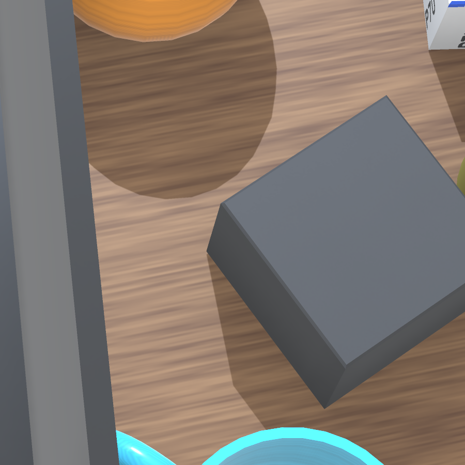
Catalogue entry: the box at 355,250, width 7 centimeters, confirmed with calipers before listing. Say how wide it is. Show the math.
Real size ≈ 7.0 cm, as given
No estimate is needed, so the answer is 7.0 cm.
